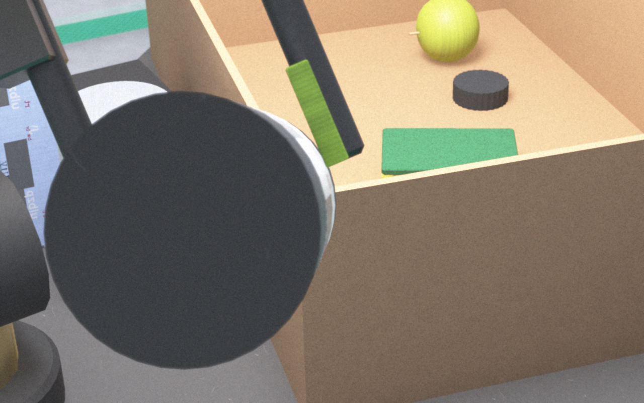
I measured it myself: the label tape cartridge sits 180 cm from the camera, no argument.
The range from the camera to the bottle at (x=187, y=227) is 27.1 cm.
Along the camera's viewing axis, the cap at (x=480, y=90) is 117.7 cm out.
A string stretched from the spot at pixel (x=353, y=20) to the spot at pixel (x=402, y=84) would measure 14.5 cm.
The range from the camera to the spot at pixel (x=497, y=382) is 84.2 cm.
